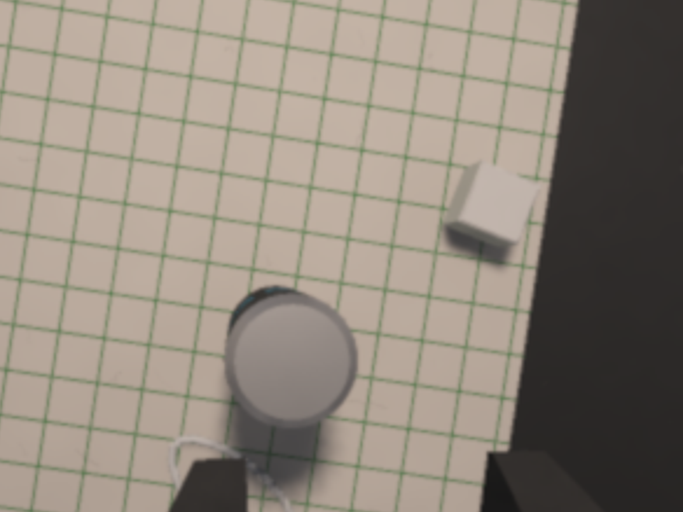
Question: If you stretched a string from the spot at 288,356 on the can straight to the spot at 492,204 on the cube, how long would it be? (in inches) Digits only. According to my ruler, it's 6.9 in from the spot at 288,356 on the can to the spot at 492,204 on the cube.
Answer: 6.9

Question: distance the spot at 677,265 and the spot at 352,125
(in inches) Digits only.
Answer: 8.5

